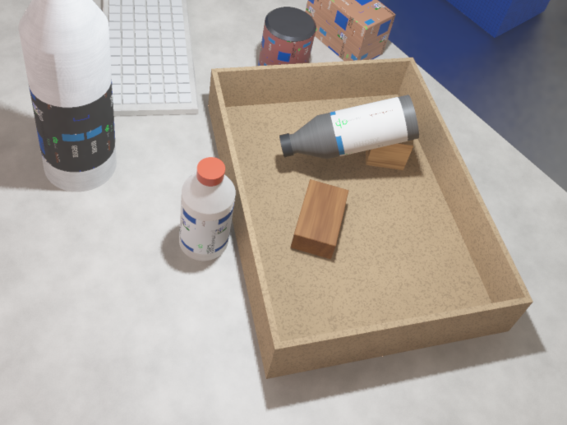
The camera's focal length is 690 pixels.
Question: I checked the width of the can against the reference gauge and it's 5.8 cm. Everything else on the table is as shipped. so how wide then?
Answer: For the can, the width is 5.8 cm.

